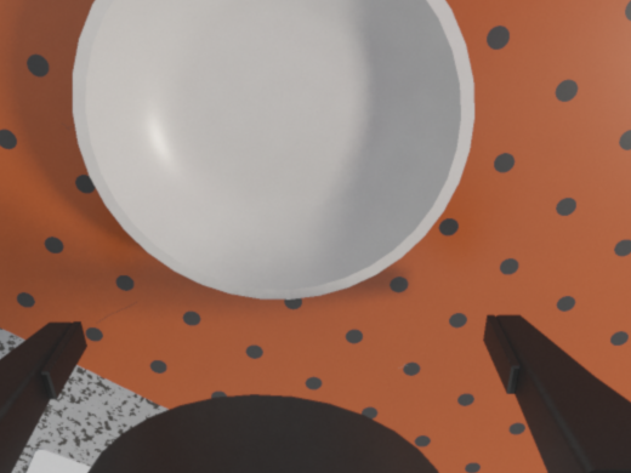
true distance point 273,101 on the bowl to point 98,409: 130 mm
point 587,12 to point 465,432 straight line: 141 mm
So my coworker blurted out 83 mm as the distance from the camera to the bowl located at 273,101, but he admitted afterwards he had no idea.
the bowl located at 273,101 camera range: 144 mm
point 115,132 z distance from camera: 137 mm
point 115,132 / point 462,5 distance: 92 mm
